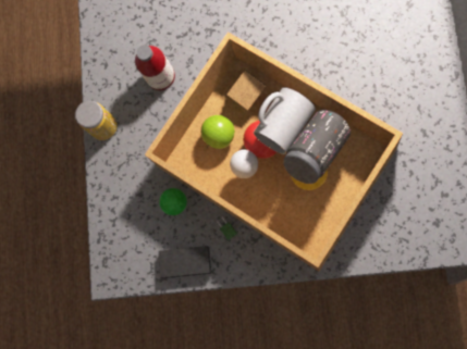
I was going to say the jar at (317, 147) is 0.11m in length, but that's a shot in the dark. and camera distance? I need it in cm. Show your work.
Real size ≈ 14.9 cm
Opposite edges: (294, 178), (339, 115)
Size in pixels = √((339 − 294)² + (178 − 115)²) = 77 px
Focal length ≈ 780 px
Distance = focal length × real size / size in pixels = 780 × 14.9 / 77 = 150.9 cm
